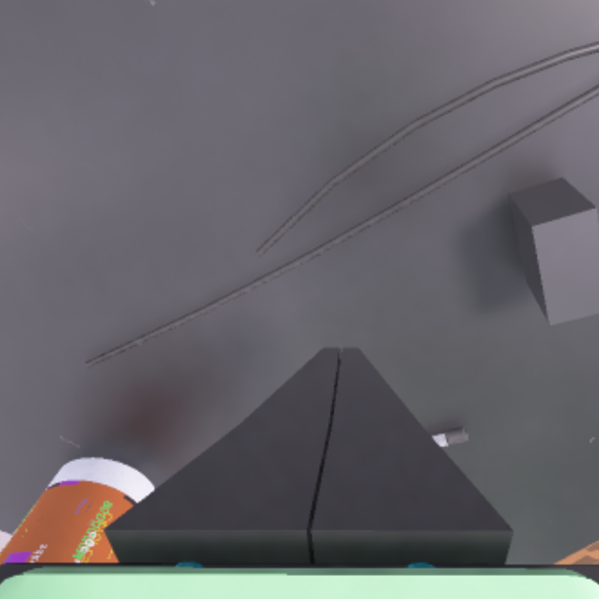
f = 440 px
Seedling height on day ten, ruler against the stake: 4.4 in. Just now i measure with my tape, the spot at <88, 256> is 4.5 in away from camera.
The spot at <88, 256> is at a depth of 4.5 in.
